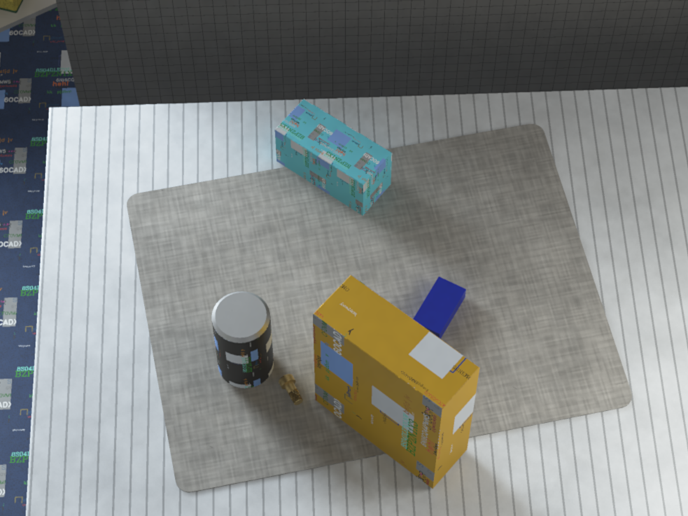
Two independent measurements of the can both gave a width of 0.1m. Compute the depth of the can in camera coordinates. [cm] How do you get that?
True size ≈ 10.0 cm (from the question)
Opposite edges: (215, 342), (271, 337)
Size in pixels = √((271 - 215)² + (342 - 337)²) = 56 px
Focal length ≈ 1680 px
Distance = focal length × true size / size in pixels = 1680 × 10.0 / 56 = 300.0 cm
